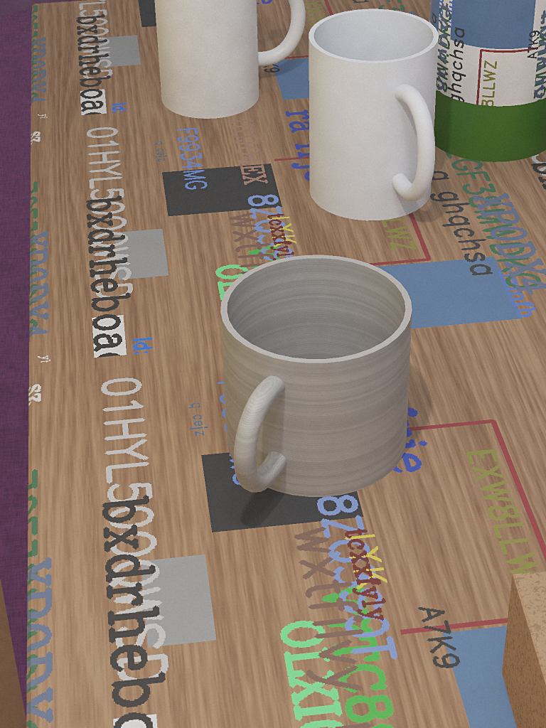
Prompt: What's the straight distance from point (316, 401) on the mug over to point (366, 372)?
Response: About 0.026 m.

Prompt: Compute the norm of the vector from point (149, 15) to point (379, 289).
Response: About 0.522 m.

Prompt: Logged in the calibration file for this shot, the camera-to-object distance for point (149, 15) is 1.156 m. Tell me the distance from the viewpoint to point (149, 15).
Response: 1.156 m.

